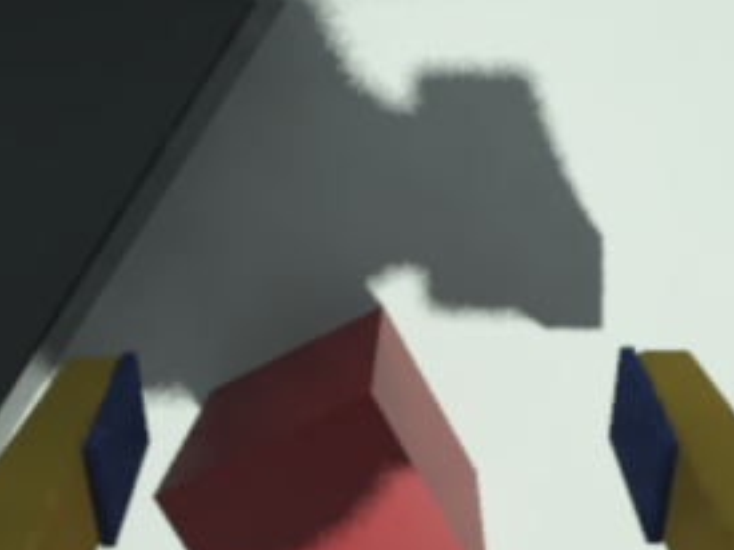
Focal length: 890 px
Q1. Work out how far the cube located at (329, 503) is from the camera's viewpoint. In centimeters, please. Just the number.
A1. 11.4

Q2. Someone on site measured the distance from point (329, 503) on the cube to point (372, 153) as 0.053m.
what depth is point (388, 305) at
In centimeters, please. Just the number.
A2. 14.6

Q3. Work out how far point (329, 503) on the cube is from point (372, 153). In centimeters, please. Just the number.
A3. 5.3

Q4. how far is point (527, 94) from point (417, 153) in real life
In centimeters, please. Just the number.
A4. 1.9

